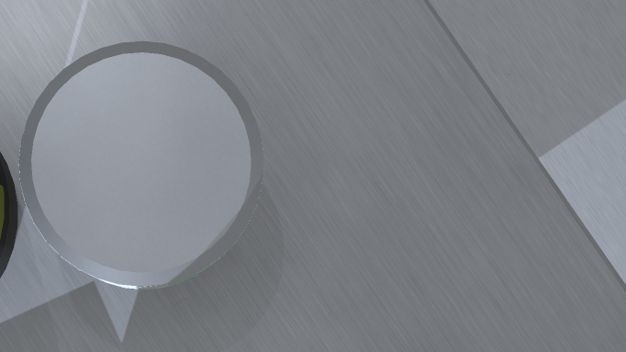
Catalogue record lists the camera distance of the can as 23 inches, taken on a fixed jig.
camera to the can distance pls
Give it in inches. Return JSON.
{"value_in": 23}

